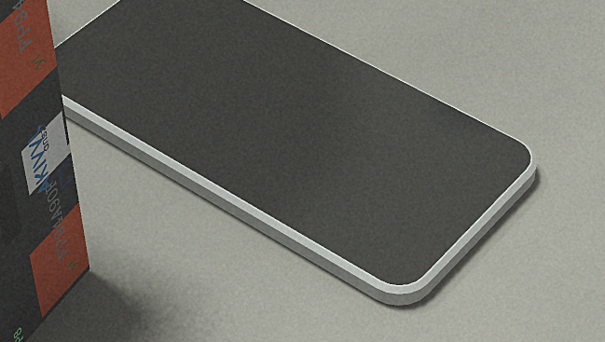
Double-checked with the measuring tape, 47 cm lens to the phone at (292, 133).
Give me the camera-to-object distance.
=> 47 cm
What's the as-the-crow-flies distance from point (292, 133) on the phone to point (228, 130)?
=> roughly 1.9 cm
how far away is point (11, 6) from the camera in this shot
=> roughly 36.1 cm
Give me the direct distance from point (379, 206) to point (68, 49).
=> roughly 11.8 cm
